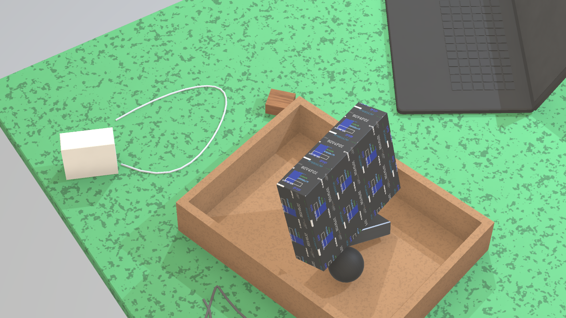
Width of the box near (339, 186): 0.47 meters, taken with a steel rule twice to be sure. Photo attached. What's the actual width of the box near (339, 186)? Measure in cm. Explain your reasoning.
Actual span ≈ 47.0 cm (given)
Answer: 47.0 cm
